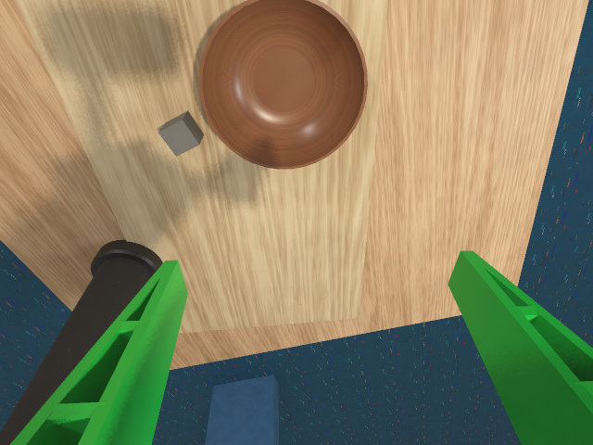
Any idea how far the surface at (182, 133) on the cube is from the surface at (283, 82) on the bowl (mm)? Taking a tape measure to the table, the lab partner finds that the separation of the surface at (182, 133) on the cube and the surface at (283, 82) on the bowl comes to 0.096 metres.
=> 96
